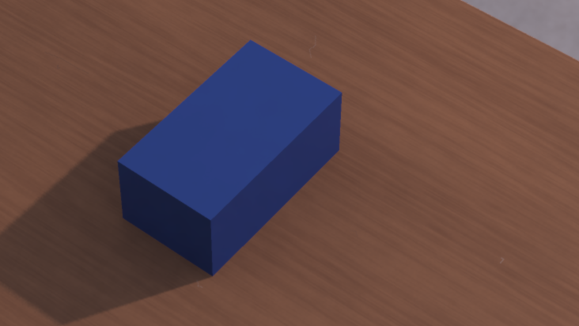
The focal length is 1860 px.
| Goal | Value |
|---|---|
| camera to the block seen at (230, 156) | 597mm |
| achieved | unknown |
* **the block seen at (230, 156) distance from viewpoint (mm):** 508
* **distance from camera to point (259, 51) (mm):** 533
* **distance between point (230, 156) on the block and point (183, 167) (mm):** 13
